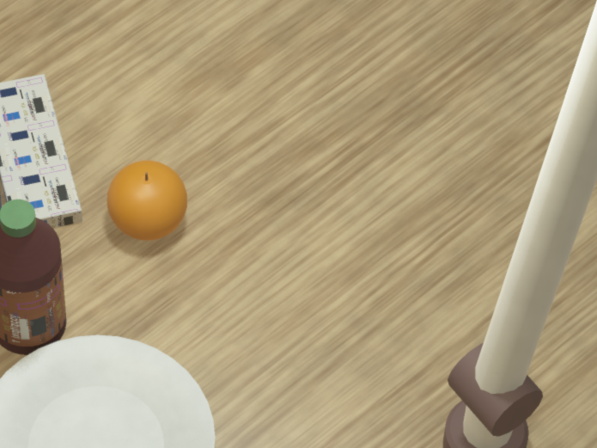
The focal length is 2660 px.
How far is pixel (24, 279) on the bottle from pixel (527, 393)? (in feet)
approximately 1.4 feet
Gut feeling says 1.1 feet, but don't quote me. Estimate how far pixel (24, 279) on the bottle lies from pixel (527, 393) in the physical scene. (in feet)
approximately 1.4 feet
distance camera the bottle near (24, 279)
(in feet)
approximately 7.4 feet
